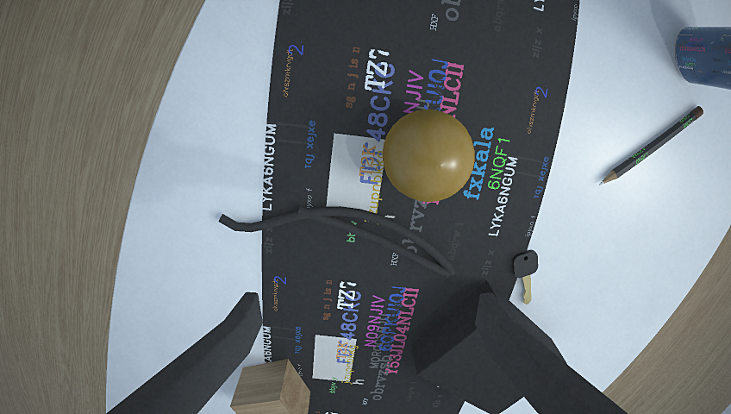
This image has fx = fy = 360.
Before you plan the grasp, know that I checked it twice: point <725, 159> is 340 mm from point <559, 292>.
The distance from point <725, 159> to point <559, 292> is 340 mm.
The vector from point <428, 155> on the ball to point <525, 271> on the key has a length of 208 mm.
